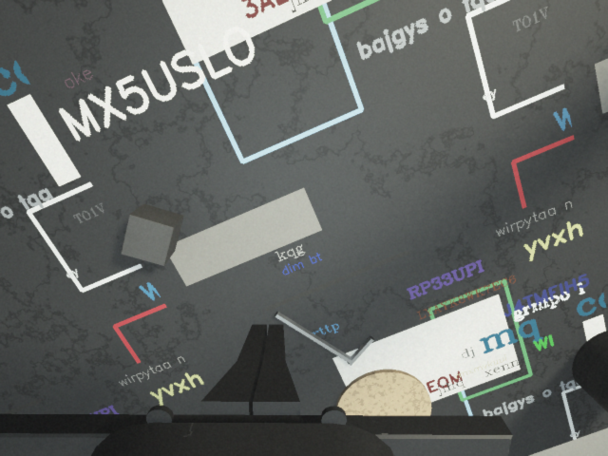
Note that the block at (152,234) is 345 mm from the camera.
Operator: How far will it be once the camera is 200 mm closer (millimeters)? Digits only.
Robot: 145
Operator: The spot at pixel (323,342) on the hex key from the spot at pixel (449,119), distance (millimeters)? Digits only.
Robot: 260
